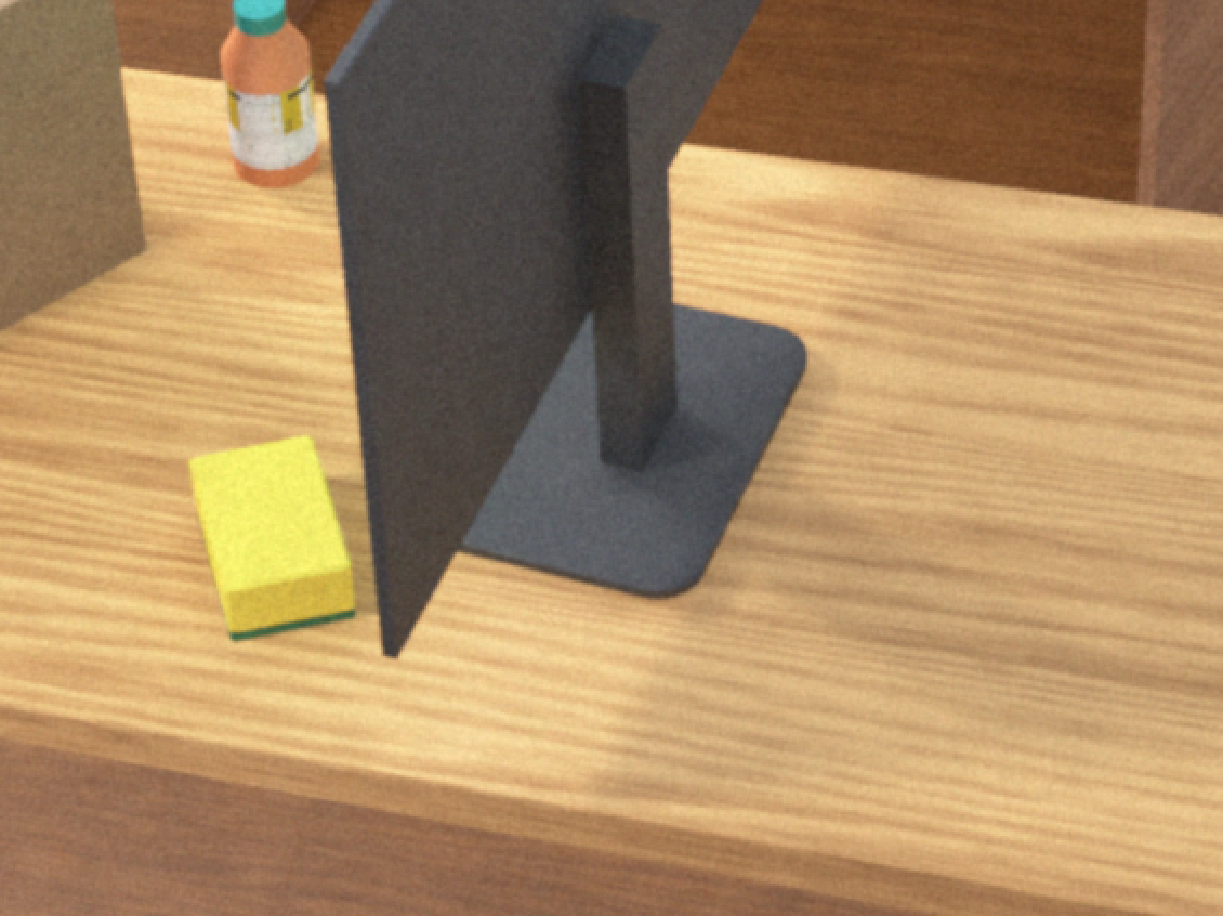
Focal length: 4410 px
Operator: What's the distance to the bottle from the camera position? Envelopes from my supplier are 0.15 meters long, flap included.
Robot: roughly 2.59 meters
